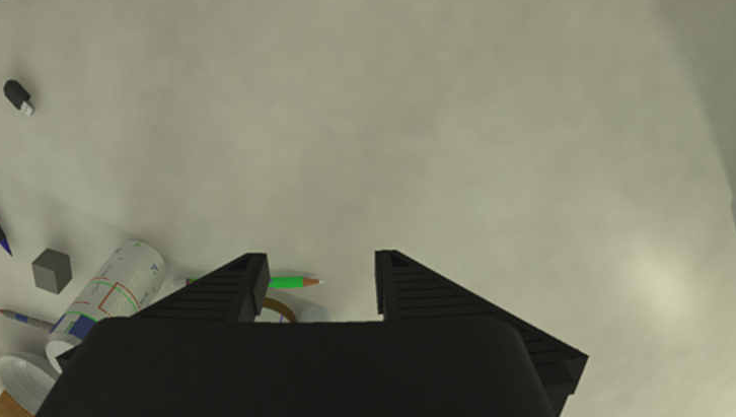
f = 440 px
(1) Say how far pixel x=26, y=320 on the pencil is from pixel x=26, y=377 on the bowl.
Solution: ~0.128 meters
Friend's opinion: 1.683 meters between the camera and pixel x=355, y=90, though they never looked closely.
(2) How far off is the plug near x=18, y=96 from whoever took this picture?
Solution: Approximately 0.276 meters.
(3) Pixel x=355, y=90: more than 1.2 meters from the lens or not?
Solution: no
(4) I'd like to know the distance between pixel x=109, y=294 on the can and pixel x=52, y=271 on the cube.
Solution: They're about 0.116 meters apart.
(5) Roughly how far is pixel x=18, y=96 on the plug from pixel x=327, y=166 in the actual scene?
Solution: About 0.274 meters.
